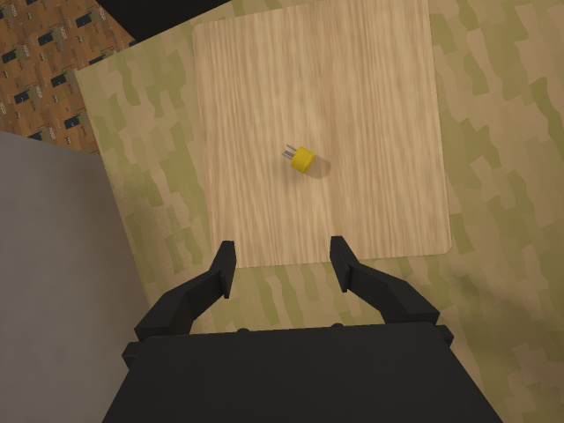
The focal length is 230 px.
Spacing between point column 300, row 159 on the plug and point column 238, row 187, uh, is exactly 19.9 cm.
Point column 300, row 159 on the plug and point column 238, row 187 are 19.9 cm apart.
